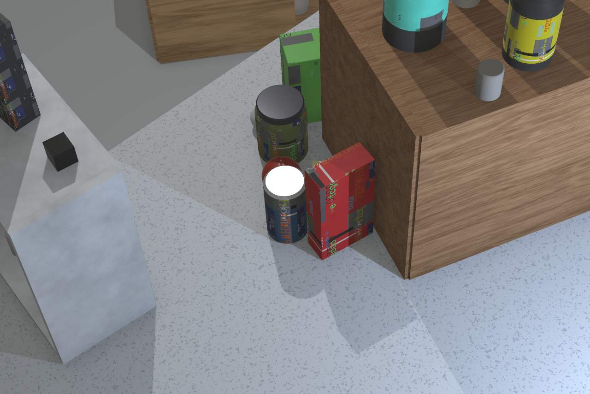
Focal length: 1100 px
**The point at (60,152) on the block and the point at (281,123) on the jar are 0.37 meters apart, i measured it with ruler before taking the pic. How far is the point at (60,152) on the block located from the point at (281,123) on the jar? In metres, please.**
0.37 m

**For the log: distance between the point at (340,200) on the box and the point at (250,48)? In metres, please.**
1.26 m

